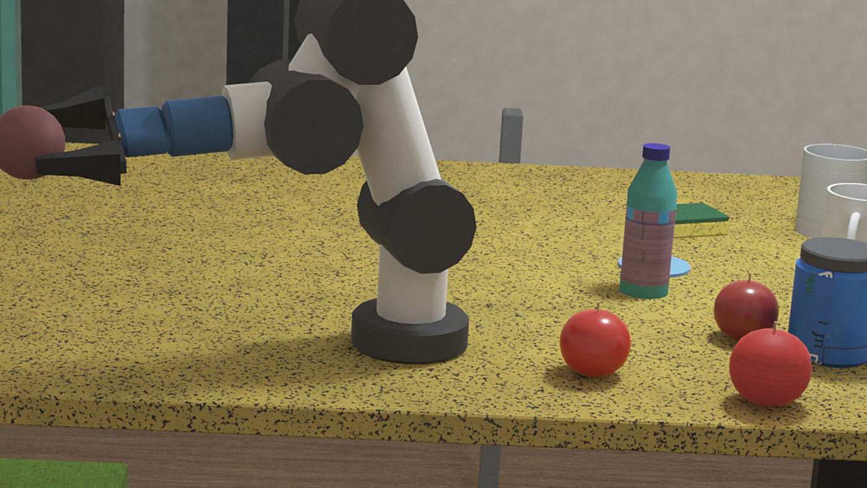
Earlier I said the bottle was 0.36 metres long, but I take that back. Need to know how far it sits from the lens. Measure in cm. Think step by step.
Actual span ≈ 17.5 cm
Edge pixels: (643, 298), (657, 143)
Apparent span = √((657 − 643)² + (298 − 143)²) = 156 px
Focal length ≈ 1740 px
Depth = focal length × actual span ÷ apparent span = 1740 × 17.5 ÷ 156 = 195.2 cm
